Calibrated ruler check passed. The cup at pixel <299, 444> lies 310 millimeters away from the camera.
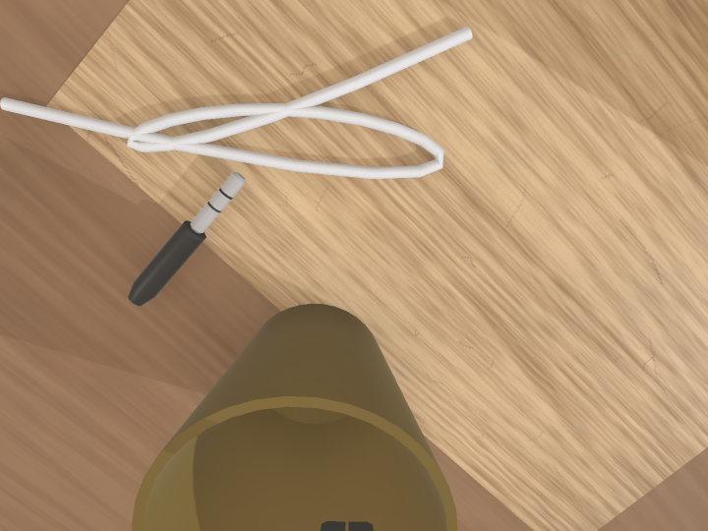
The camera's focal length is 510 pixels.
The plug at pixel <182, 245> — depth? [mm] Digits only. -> 284
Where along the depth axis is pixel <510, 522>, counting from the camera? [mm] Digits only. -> 362
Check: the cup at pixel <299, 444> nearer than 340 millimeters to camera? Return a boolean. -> True
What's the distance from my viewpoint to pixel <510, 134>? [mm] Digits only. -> 286
